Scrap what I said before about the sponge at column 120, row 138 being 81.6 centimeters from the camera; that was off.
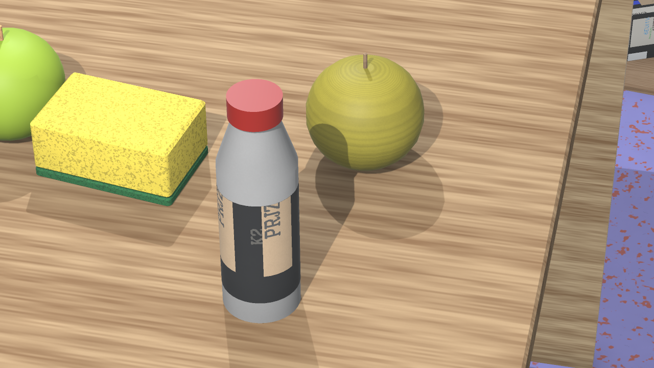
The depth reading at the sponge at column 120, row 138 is 113.1 centimeters.
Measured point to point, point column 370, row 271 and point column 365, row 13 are 27.4 centimeters apart.
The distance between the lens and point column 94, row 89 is 117.1 centimeters.
